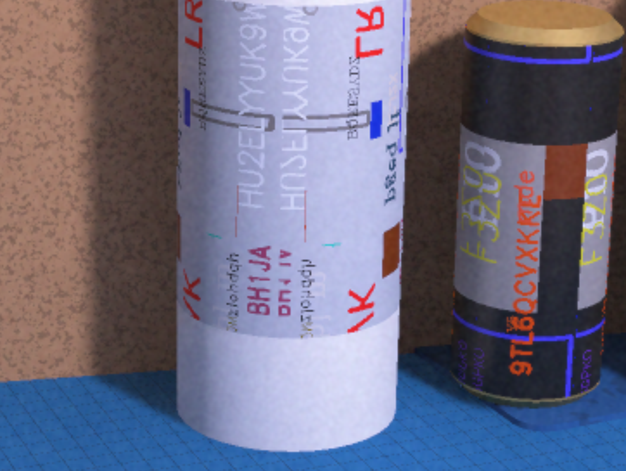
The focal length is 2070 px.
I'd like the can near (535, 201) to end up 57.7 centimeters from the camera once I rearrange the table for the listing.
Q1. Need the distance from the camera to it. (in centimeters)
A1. Around 69.2 centimeters.

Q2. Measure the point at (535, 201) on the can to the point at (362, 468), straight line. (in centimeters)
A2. Somewhere around 10.6 centimeters.

